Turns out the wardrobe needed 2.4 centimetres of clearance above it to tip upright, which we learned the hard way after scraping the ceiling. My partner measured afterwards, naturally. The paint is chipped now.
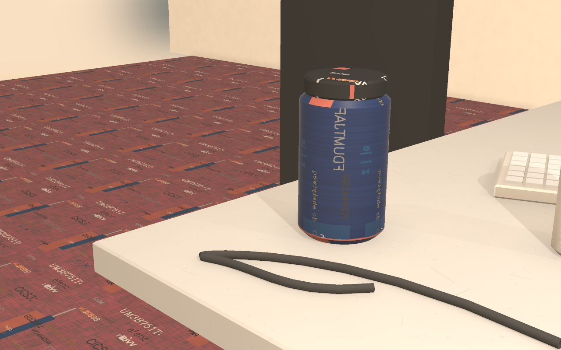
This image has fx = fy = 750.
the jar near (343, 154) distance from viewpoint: 60.1 centimetres.
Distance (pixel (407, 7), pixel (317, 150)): 141.1 centimetres.
